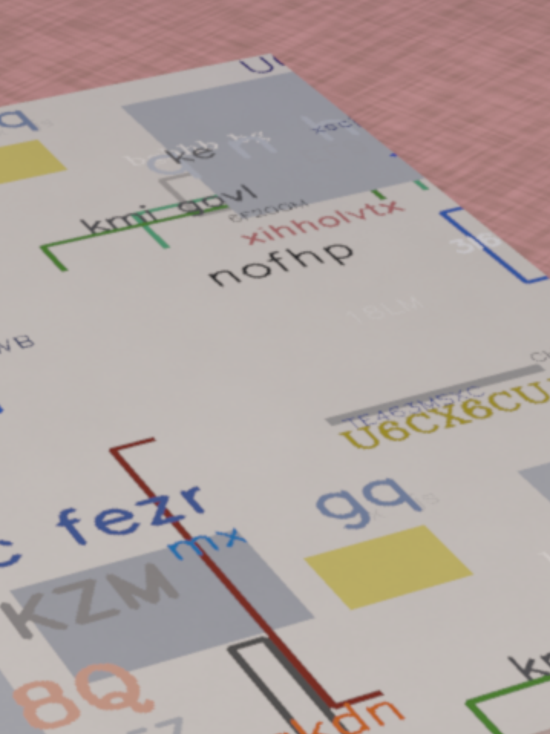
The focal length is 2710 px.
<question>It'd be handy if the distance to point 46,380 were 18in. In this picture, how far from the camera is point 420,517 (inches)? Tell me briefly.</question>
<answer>Depth: 14in.</answer>
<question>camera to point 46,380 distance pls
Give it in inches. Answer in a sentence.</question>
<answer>The depth is 15in.</answer>
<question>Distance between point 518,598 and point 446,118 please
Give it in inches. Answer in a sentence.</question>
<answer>It's about 6in.</answer>
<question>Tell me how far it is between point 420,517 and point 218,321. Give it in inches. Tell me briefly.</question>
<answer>2in or so.</answer>
